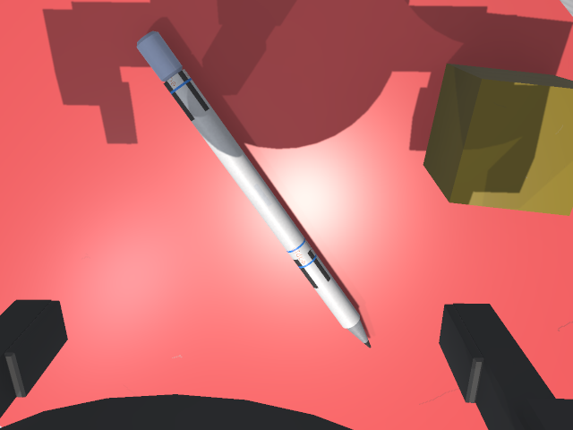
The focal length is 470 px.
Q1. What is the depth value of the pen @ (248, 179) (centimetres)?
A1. Somewhere near 15.4cm.

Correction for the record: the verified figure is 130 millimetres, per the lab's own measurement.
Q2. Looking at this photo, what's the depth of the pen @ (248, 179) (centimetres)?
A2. That's 13cm.

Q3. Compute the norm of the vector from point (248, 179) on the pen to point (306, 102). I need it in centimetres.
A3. It comes to 2.6cm.

